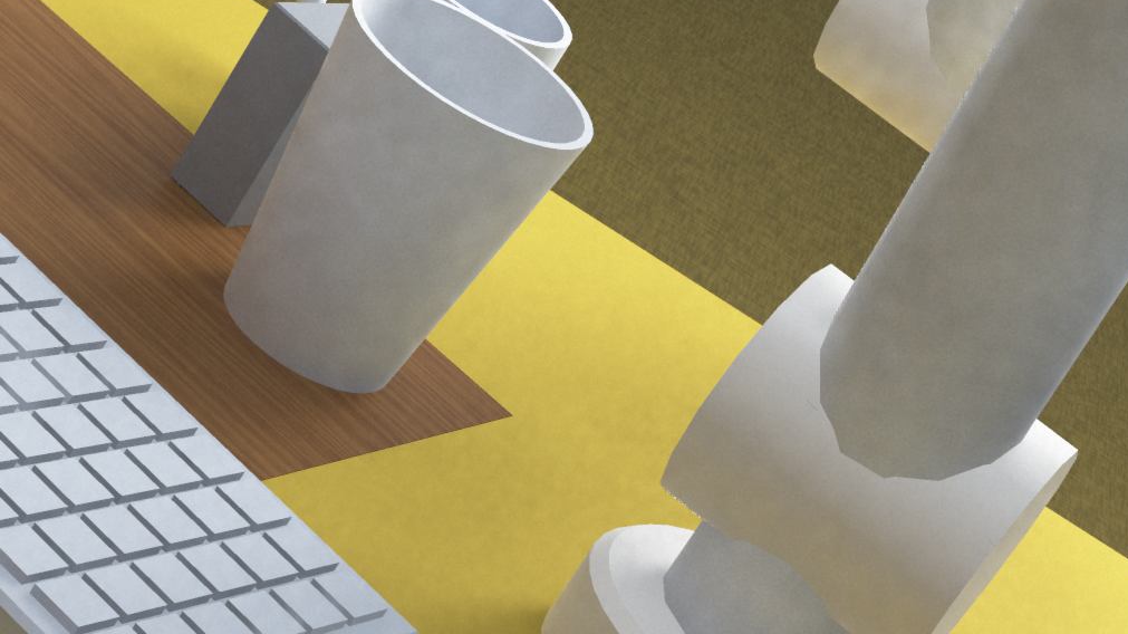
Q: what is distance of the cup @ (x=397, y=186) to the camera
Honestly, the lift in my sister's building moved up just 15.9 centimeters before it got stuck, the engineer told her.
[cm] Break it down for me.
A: Physical span: about 12.4 cm
Edge pixels: (330, 387), (490, 26)
Apparent span = sqrt((490 - 330)^2 + (387 - 26)^2) = 395 px
Focal length: about 3440 px
Distance from the camera = focal length * physical span / apparent span = 3440 * 12.4 / 395 = 108.0 cm
